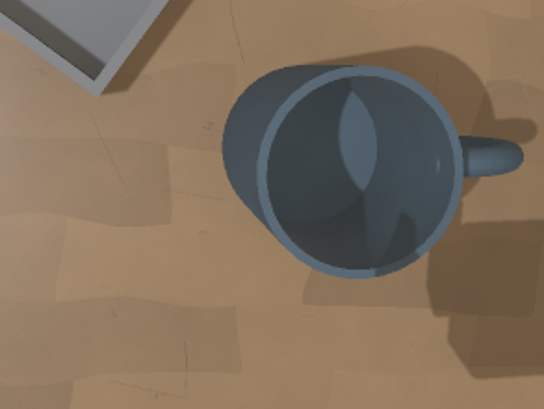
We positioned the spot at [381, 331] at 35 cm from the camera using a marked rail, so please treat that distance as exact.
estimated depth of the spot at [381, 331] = 35 cm
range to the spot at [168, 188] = 33.2 cm
